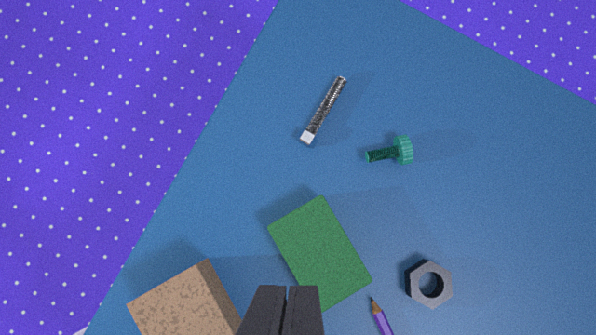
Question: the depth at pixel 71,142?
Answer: 1055 millimetres

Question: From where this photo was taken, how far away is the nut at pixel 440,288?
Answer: 418 millimetres

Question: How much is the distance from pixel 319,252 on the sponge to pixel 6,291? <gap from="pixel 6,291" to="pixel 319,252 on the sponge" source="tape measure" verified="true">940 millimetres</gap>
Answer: 940 millimetres

